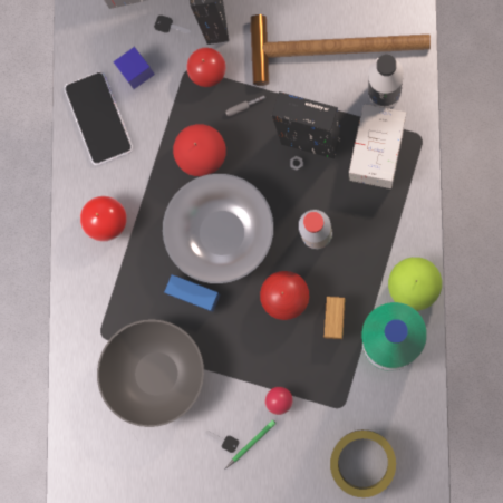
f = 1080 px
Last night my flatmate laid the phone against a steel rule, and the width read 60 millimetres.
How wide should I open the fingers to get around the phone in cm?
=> 6 centimetres
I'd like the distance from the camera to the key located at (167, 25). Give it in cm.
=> 152 centimetres
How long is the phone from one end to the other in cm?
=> 12 centimetres
